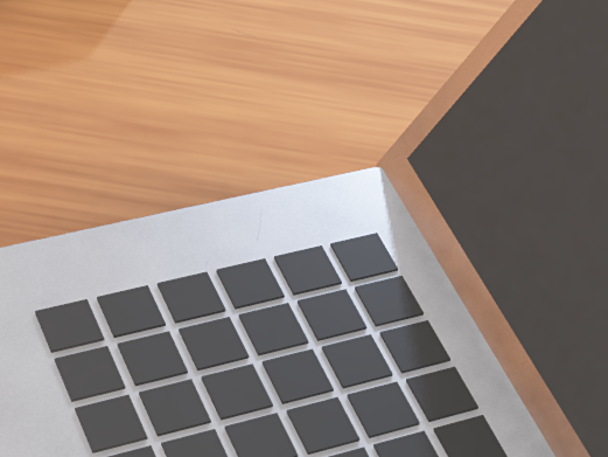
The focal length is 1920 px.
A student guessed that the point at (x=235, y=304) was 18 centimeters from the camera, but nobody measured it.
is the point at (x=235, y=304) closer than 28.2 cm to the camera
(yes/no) No.
